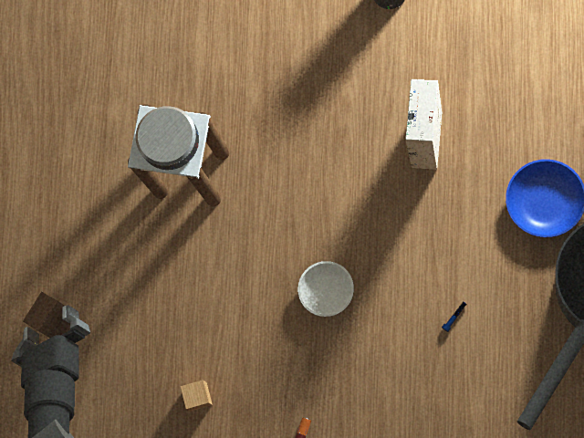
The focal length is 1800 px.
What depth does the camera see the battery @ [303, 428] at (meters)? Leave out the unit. 2.6
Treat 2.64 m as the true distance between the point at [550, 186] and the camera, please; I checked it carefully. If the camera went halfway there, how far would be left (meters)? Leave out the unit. 1.32
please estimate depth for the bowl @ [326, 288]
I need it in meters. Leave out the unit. 2.65
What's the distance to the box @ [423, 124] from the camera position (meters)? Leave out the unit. 2.51
